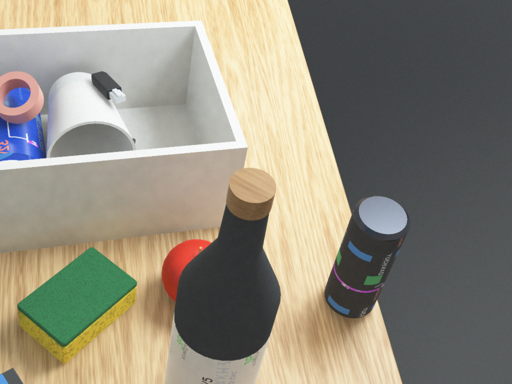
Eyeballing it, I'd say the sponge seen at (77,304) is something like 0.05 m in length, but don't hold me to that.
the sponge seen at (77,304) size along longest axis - 0.1 m
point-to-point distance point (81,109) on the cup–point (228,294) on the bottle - 0.34 m
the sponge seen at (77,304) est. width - 0.07 m
